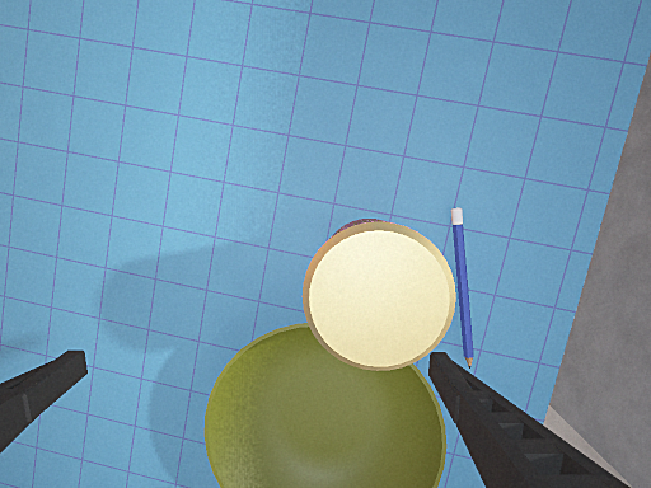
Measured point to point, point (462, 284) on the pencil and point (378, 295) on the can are 12.6 cm apart.
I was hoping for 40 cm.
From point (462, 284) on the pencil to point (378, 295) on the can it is 12.6 cm.
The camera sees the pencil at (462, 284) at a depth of 25.2 cm.
